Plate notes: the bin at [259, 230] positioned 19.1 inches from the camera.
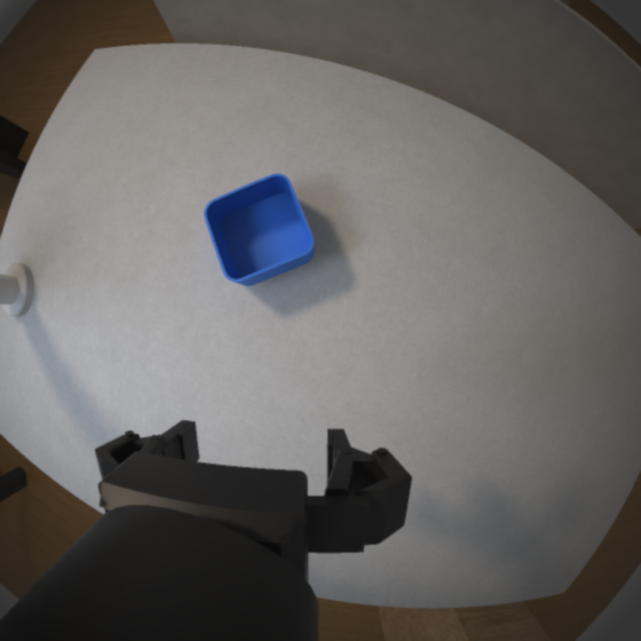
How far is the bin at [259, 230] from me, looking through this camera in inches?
19.1 inches
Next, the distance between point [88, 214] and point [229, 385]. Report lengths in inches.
Approx. 17.7 inches
